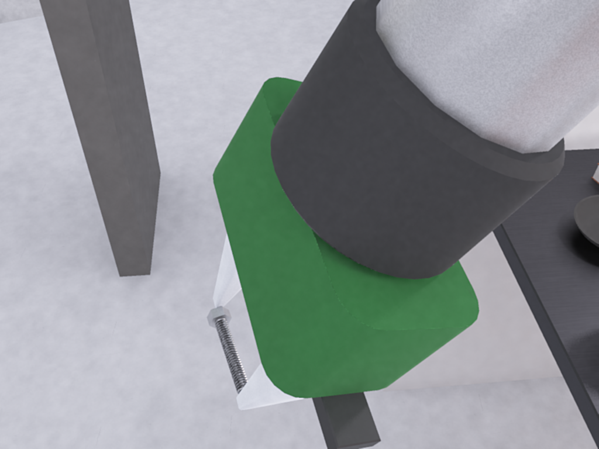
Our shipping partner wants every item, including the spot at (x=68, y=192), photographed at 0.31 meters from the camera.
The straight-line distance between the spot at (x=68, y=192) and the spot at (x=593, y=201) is 1.87 meters.
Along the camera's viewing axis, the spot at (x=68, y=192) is 2.2 meters out.
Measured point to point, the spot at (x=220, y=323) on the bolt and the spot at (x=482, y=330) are 1.32 meters apart.
